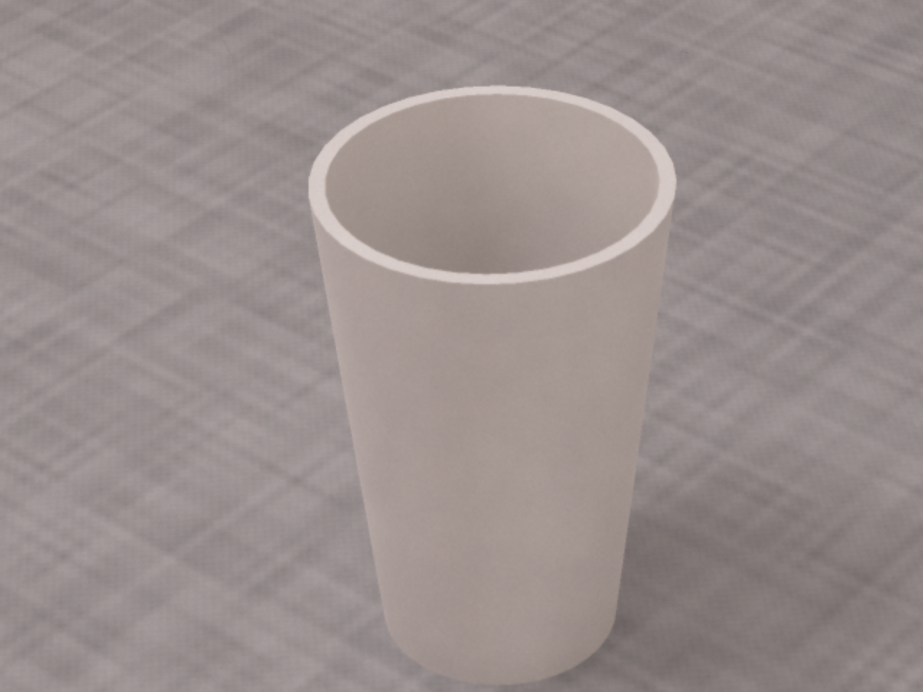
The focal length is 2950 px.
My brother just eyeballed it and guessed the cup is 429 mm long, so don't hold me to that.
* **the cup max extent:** 115 mm.
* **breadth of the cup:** 57 mm.
